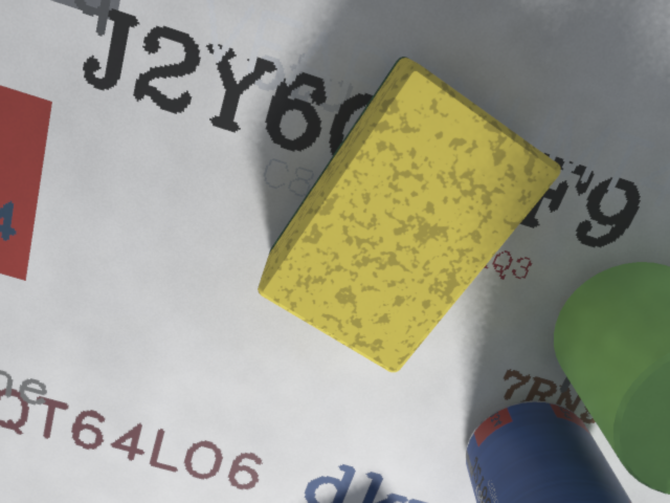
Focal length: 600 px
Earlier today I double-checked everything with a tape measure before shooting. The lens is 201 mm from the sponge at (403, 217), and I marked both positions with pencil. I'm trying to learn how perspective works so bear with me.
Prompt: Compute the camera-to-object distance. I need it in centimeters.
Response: 20.1

